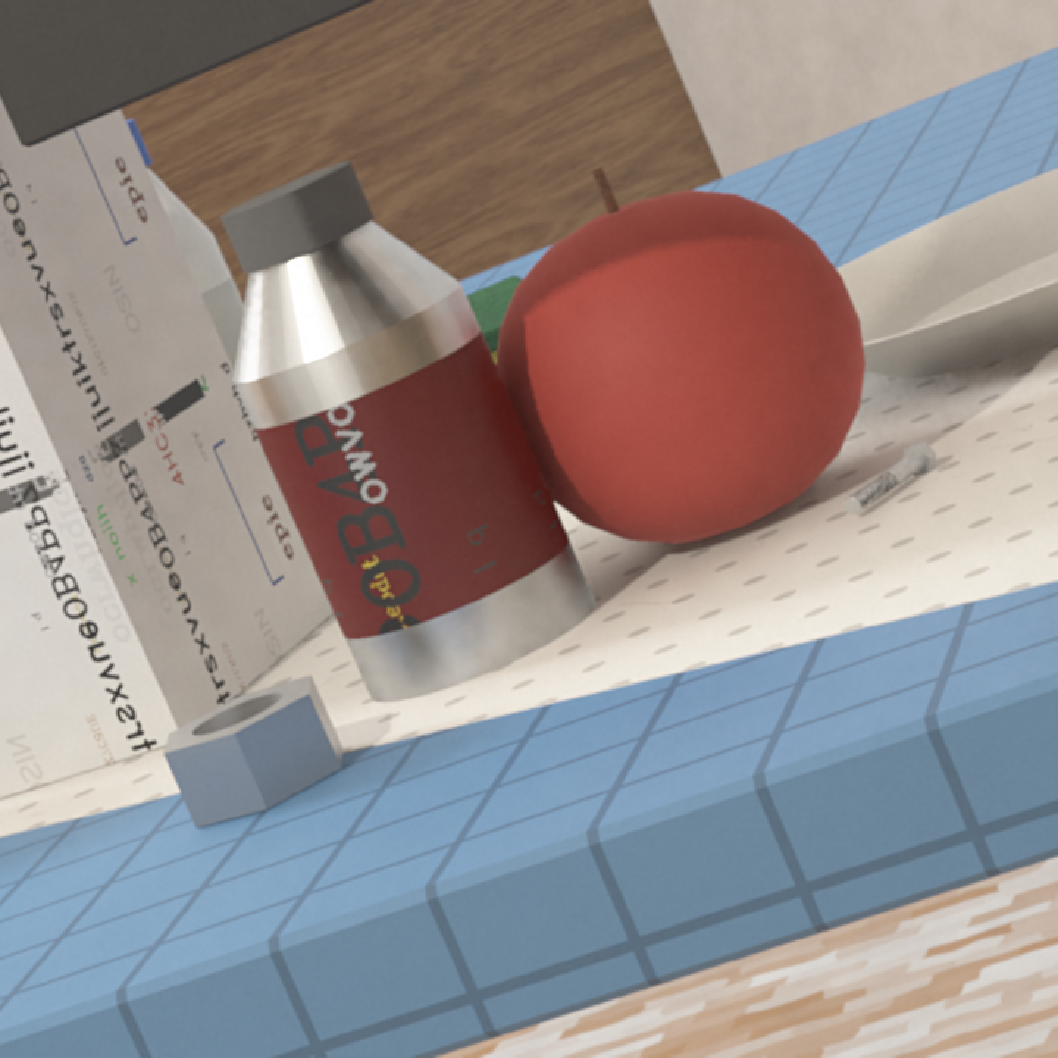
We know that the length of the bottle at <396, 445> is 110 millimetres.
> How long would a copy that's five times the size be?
550 millimetres
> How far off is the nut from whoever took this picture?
823 millimetres
